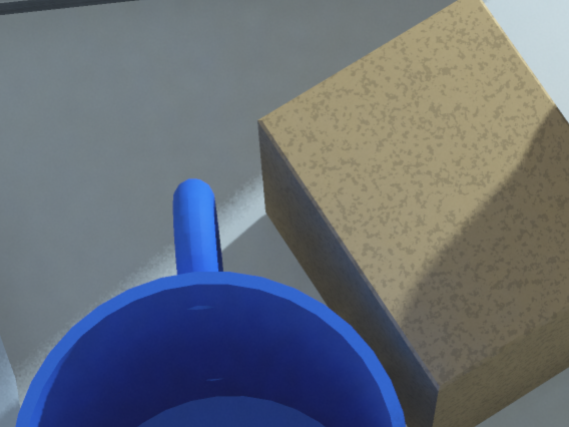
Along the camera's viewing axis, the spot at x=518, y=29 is 0.71 m out.
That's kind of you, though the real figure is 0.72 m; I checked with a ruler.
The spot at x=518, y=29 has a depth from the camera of 0.72 m.
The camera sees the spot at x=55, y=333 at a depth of 0.7 m.
